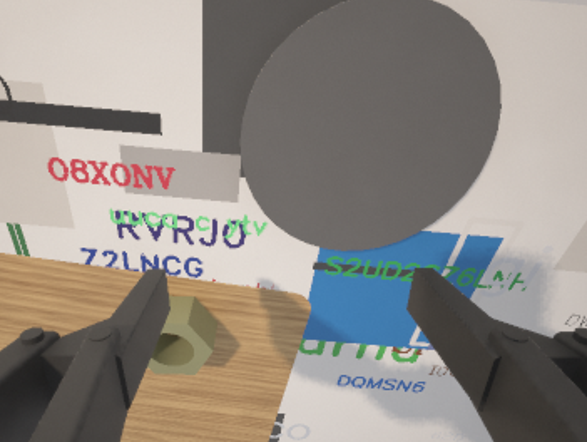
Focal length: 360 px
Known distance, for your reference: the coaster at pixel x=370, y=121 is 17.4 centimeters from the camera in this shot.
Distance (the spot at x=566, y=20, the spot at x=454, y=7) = 4.6 centimeters
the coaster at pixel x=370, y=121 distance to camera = 17.4 centimeters
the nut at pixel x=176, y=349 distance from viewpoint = 23 centimeters
